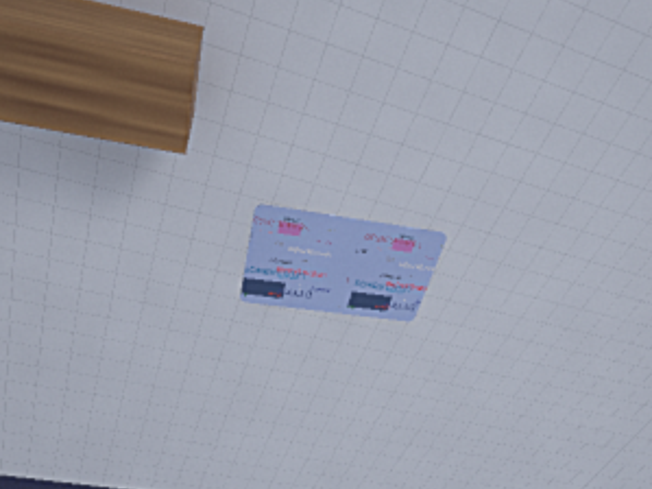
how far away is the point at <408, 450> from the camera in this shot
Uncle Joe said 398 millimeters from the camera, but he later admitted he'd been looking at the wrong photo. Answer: ~384 millimeters.
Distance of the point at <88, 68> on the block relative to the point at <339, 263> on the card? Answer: ~133 millimeters.
